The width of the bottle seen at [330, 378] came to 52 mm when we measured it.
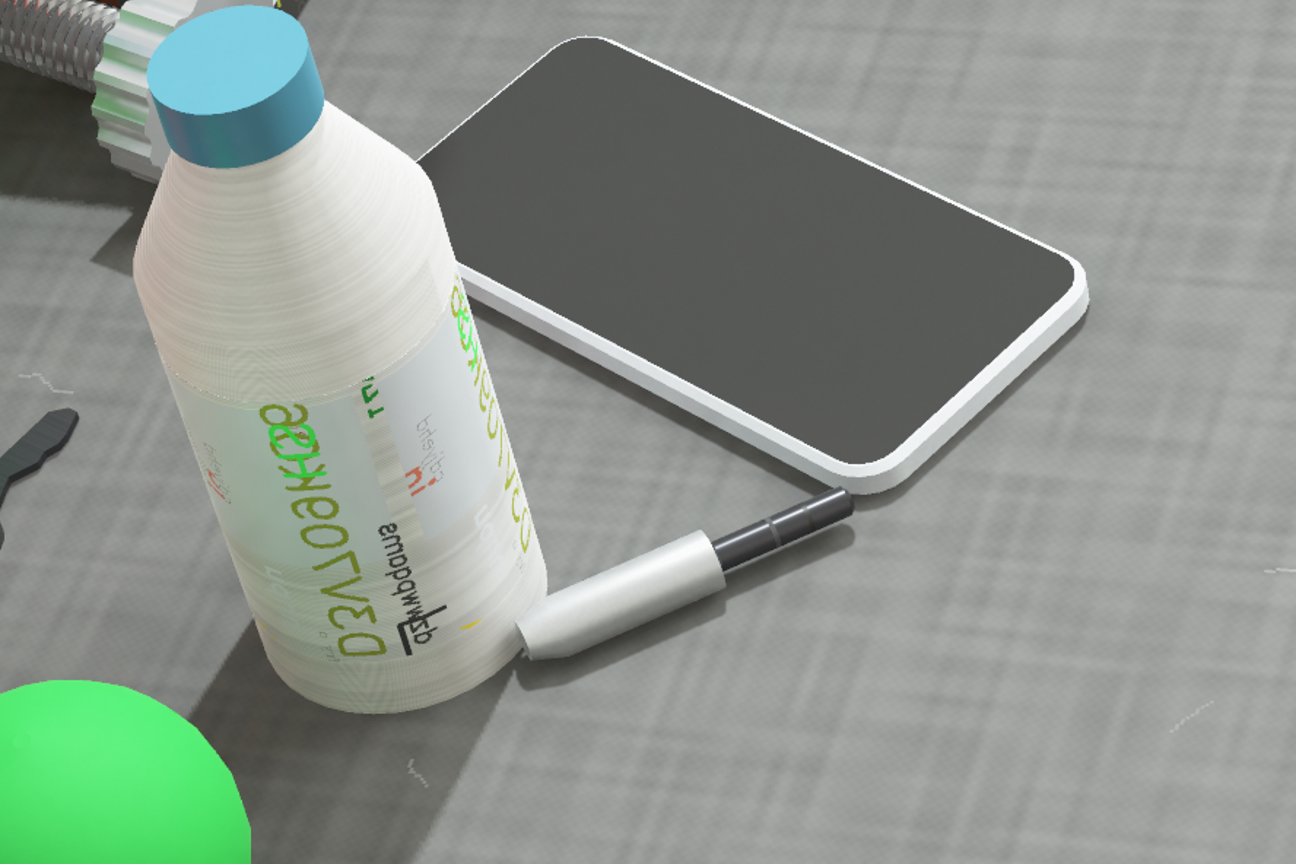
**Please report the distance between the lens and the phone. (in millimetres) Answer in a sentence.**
That's 944 mm.

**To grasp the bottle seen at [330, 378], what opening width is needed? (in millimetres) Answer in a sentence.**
It's 52 mm.

